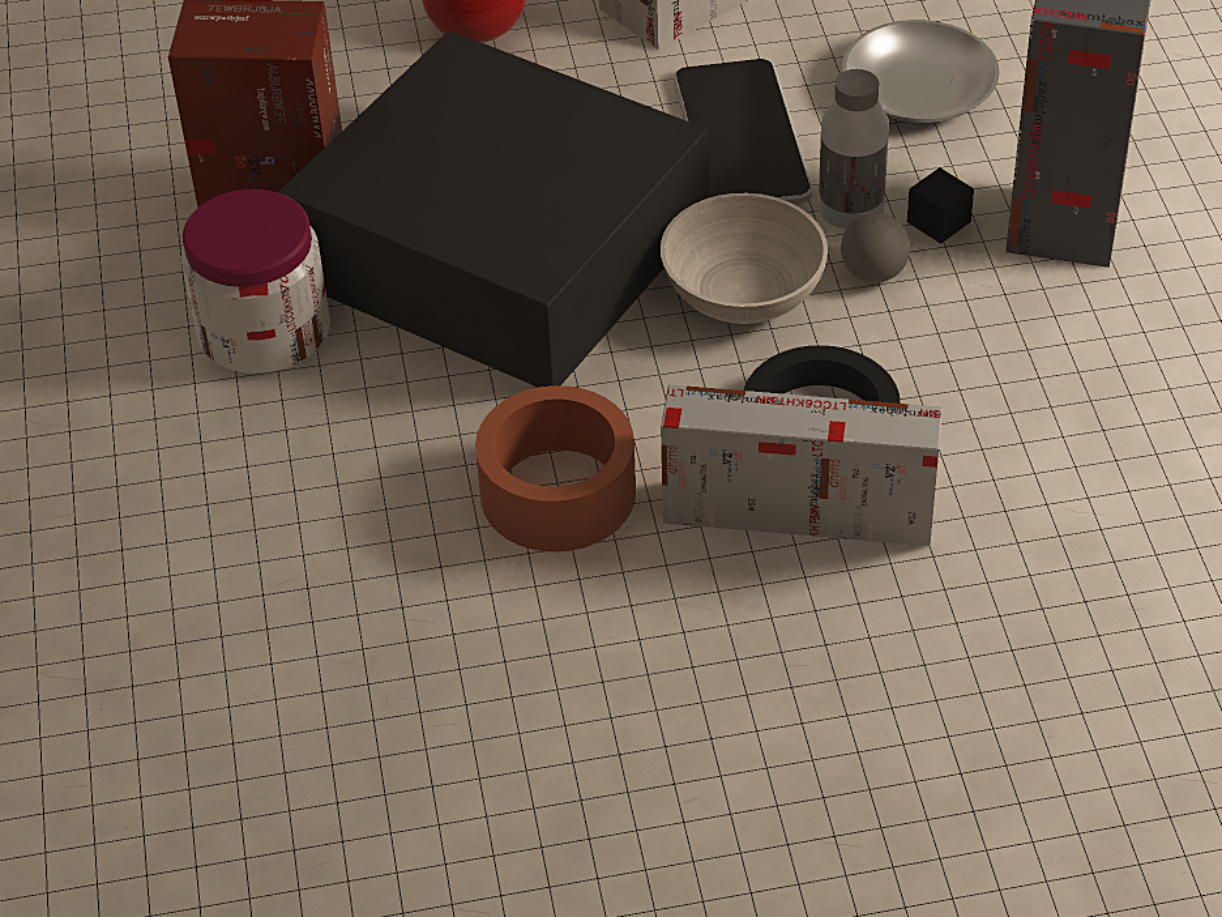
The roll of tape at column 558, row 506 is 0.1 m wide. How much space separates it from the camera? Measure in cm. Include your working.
Actual size = 10.0 cm (as stated)
Edges: (478, 476), (634, 461)
Size in pixels = sqrt((634 - 478)^2 + (476 - 461)^2) = 157 px
Focal length: about 2610 px
Distance from the camera = focal length * actual size / size in pixels = 2610 * 10.0 / 157 = 166.2 cm
